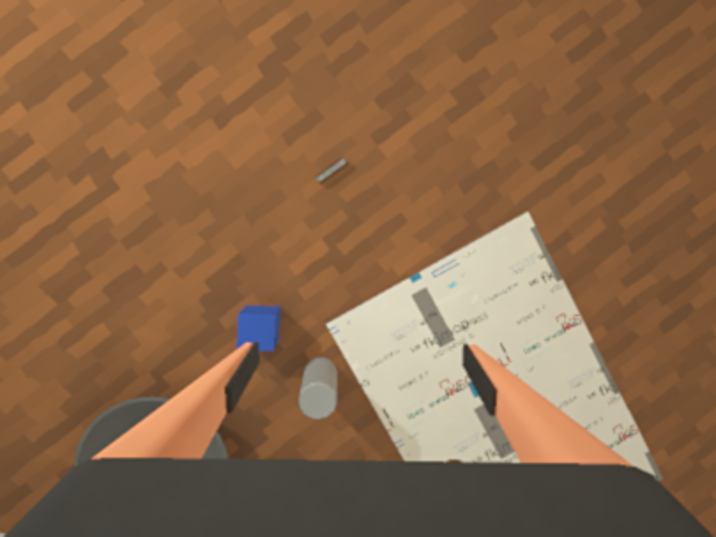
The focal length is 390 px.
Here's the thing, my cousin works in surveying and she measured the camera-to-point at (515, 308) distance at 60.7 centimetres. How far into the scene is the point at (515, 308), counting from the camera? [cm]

60.7 cm

